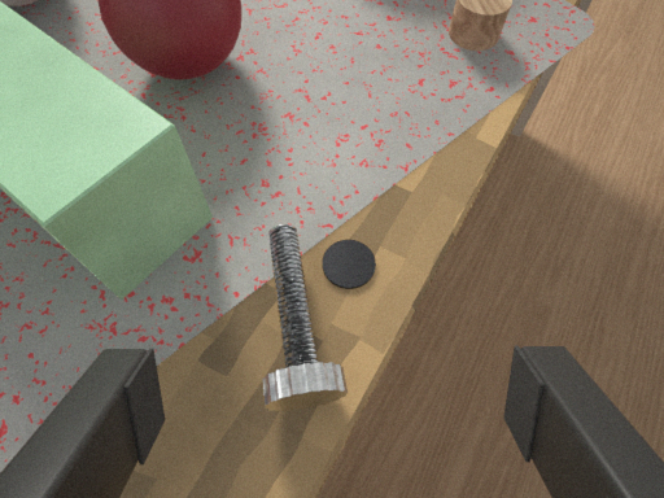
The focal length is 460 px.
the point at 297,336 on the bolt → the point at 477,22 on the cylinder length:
19.6 centimetres.
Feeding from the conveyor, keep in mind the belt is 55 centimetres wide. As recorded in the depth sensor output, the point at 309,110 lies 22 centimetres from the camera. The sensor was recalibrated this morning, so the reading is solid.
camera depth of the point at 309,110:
22 centimetres.
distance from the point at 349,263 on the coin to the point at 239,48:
13.7 centimetres.
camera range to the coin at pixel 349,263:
18 centimetres.
